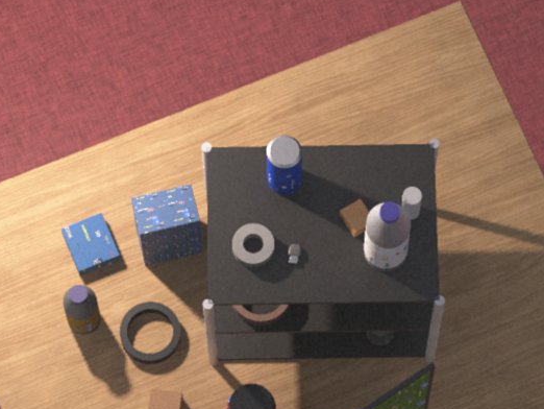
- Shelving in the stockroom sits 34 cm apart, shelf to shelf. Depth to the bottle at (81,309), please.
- 460 cm
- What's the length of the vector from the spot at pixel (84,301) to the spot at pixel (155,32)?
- 107 cm
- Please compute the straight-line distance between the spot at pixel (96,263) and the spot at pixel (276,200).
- 42 cm
